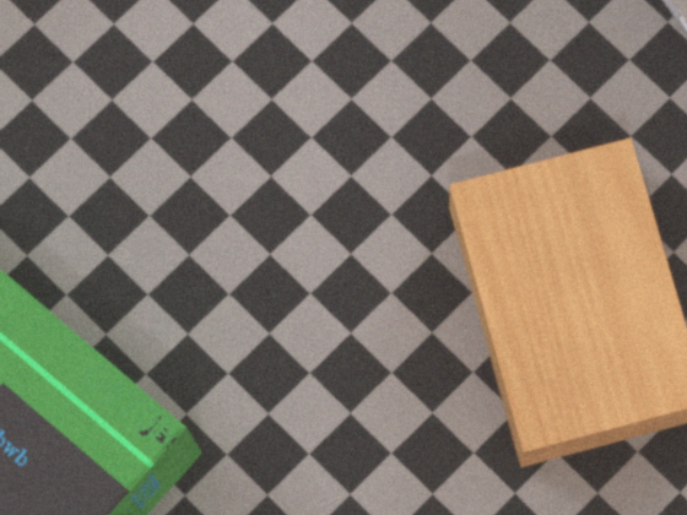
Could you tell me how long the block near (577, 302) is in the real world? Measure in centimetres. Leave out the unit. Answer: 6.3
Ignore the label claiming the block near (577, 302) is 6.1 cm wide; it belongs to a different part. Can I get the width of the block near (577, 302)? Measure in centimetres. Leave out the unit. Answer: 4.2
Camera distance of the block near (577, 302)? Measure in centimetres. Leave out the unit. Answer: 55.9
